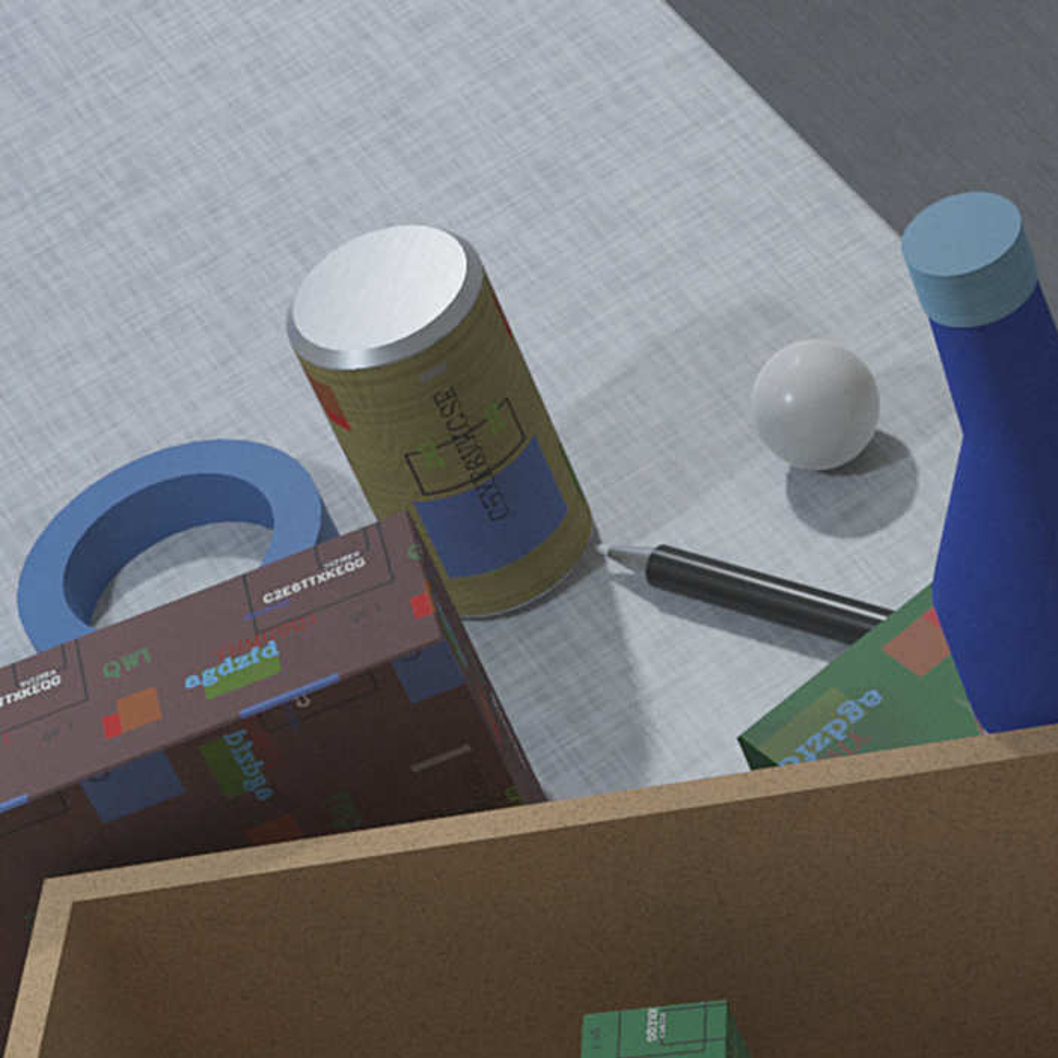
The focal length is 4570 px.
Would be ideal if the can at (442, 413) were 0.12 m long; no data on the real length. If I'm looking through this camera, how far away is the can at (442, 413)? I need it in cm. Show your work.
Real span: about 13.3 cm
Edges: (356, 240), (530, 603)
Span in pixels = sqrt((530 - 356)^2 + (603 - 240)^2) = 403 px
Distance from the camera = focal length * real span / span in pixels = 4570 * 13.3 / 403 = 150.8 cm
